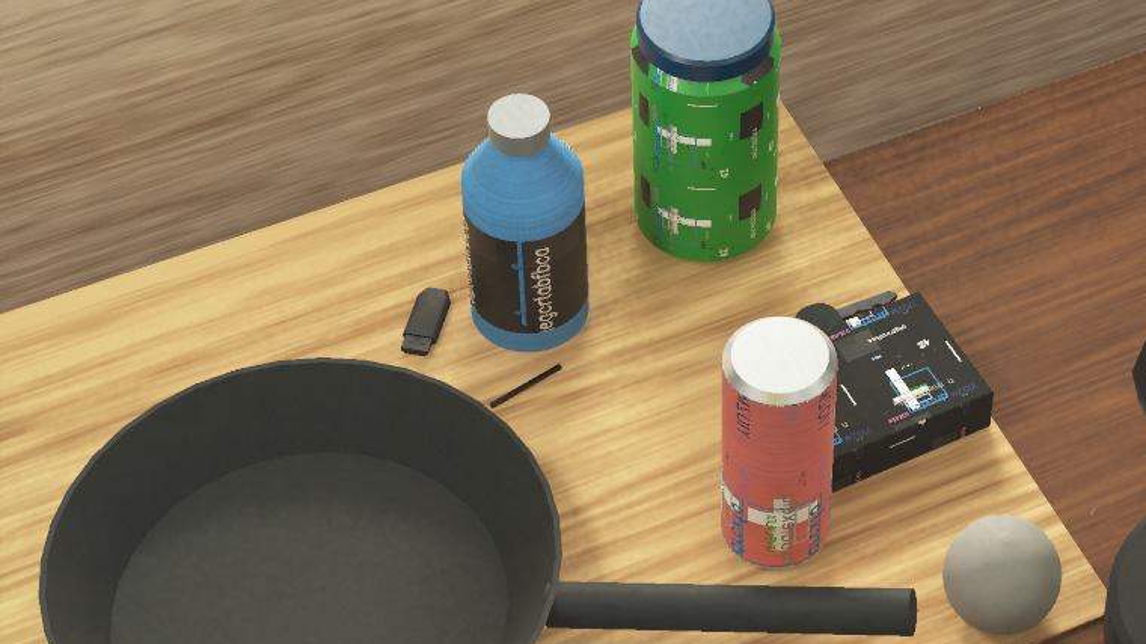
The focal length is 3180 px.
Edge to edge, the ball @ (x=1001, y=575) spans 6 centimeters.
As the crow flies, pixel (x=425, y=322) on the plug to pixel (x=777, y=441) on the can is 25 centimeters.
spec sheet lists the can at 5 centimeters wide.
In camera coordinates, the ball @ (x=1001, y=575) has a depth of 143 centimeters.
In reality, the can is 5 centimeters wide.
